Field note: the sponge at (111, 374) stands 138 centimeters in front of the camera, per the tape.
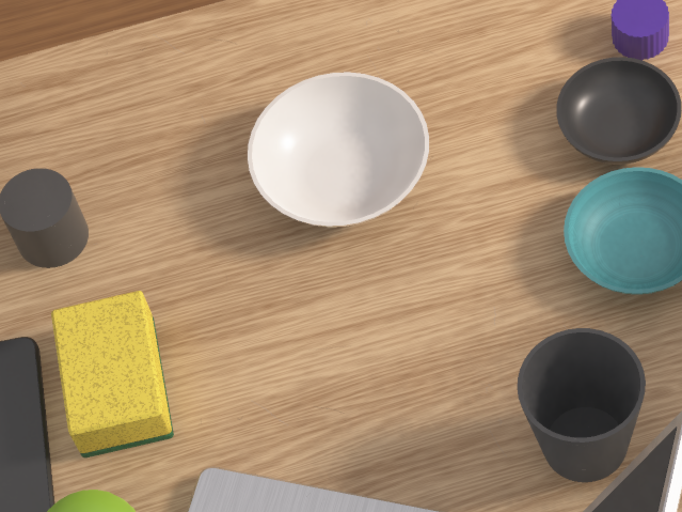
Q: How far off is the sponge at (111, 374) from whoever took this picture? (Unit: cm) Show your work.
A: Depth = 138.0 cm (from the question)
So the depth is 138.0 cm.
